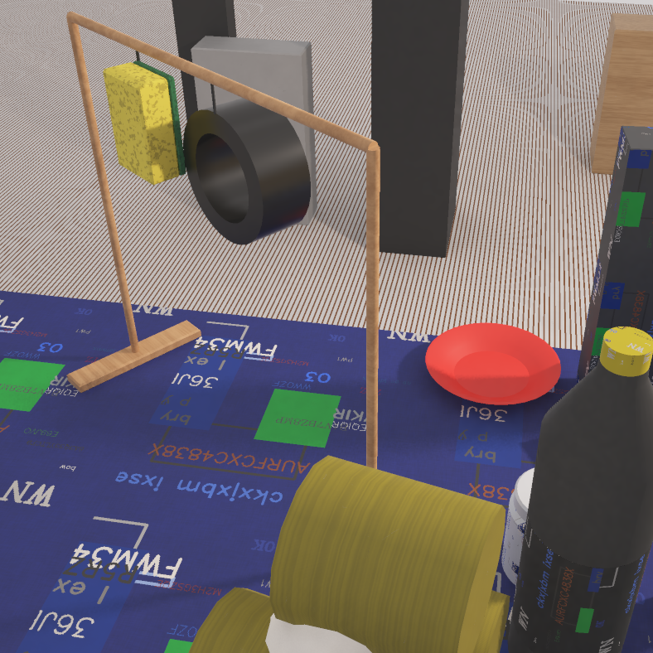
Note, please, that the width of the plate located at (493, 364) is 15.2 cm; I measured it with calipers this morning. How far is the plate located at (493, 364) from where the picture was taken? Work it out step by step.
True span ~ 15.2 cm (your figure)
Endpoints: (426, 358), (560, 368)
Span in the image = sqrt((560 - 426)**2 + (368 - 358)**2) = 134 px
Focal length ~ 860 px
Distance from the camera = focal length * true span / span in the image = 860 * 15.2 / 134 = 97.6 cm
